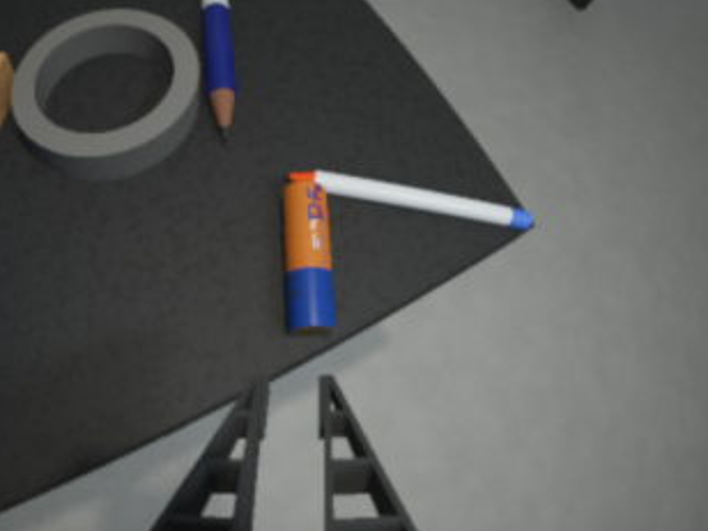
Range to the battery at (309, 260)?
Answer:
22.1 cm
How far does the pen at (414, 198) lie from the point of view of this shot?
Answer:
26.1 cm
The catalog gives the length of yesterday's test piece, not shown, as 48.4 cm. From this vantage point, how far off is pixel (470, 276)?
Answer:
111.1 cm
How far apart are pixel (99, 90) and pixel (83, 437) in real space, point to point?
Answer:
18.5 cm
